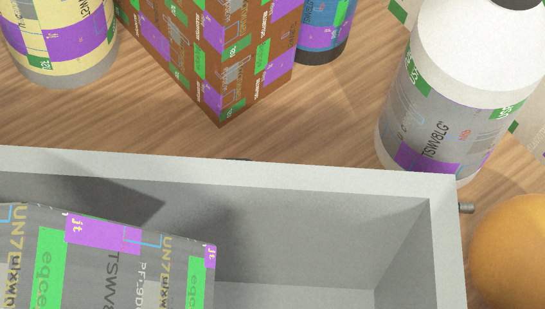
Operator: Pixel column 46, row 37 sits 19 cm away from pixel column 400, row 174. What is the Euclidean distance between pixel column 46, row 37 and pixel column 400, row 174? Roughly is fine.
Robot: 19 cm.
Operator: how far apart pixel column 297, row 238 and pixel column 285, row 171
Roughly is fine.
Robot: 5 cm.
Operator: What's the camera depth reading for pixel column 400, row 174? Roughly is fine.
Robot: 28 cm.
